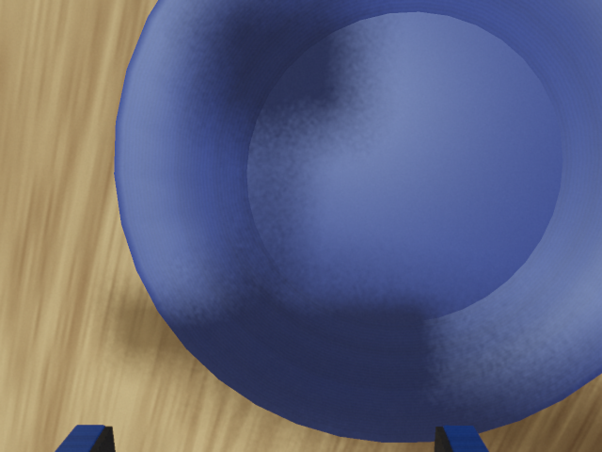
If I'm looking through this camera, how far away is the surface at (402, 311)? 20.7cm
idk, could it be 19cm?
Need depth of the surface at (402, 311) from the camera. 20.7cm
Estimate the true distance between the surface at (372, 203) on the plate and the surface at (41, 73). 13.6cm
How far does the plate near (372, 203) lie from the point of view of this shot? 19.5cm
